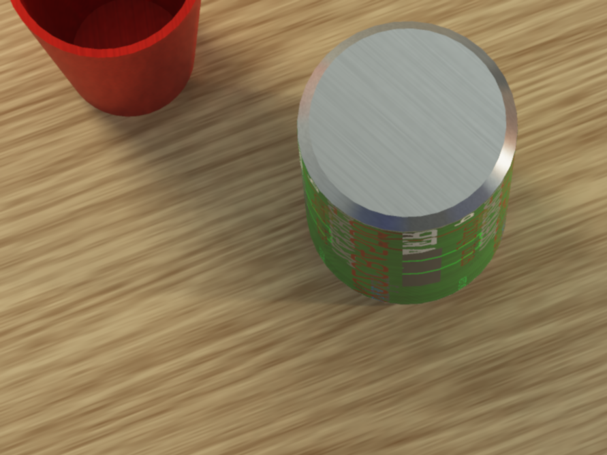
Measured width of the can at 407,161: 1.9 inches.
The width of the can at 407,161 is 1.9 inches.
